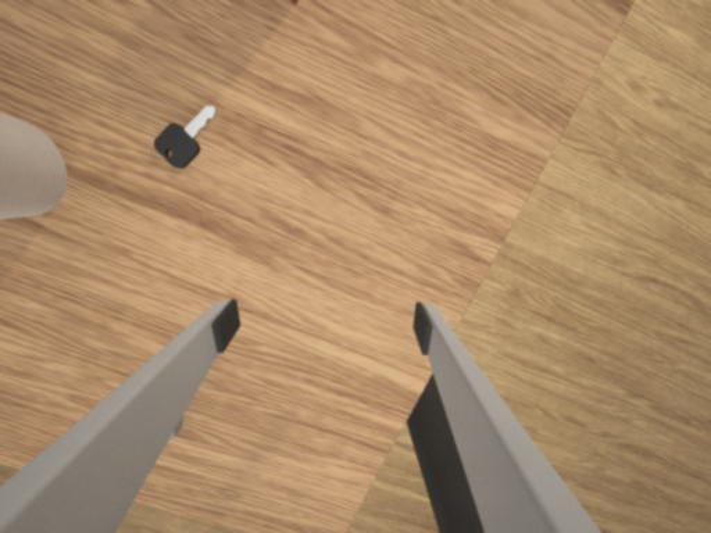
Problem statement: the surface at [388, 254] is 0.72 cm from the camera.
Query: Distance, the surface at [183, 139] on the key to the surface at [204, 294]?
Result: 9.2 cm.
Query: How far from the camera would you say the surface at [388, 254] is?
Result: It looks closer to 17.2 cm, so I'd double-check that 0.72 cm.
